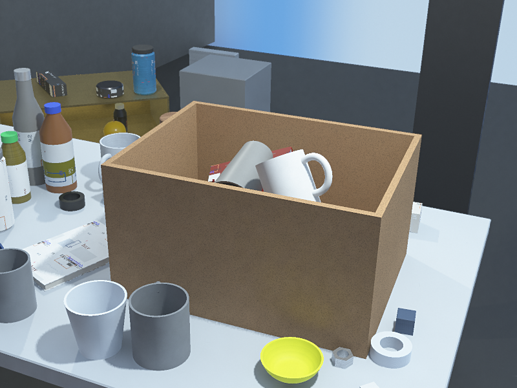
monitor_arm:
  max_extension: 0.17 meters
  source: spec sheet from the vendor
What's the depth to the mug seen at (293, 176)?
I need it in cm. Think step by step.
Real span ≈ 10.7 cm
Edges: (255, 165), (331, 179)
Span in pixels = √((331 - 255)² + (179 - 165)²) = 77 px
Focal length ≈ 710 px
Depth = focal length × real span / span in pixels = 710 × 10.7 / 77 = 98.7 cm
